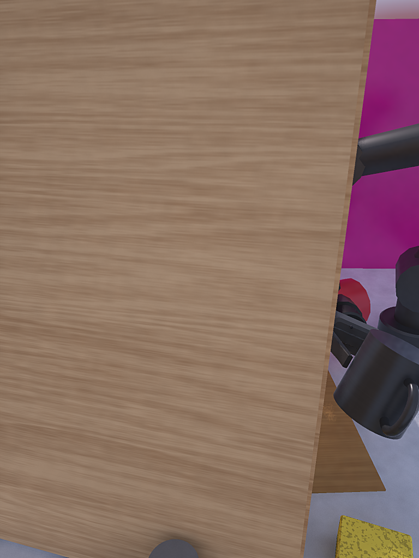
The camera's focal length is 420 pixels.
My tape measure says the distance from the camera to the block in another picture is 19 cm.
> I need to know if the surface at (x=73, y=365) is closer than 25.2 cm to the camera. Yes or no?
No
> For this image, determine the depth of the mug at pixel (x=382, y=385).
44.3 cm
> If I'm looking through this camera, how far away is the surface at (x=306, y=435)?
29.6 cm
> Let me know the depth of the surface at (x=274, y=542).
34.8 cm
